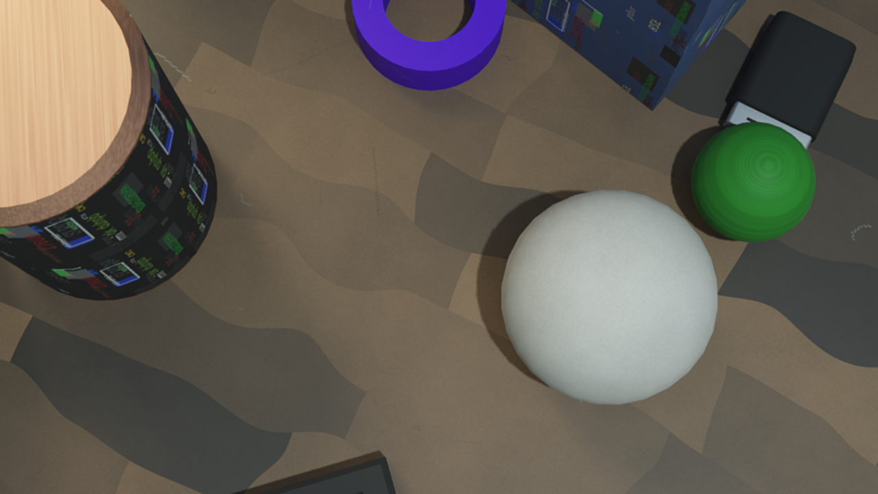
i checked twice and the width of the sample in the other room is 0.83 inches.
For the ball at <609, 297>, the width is 2.5 inches.
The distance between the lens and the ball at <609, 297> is 13.6 inches.
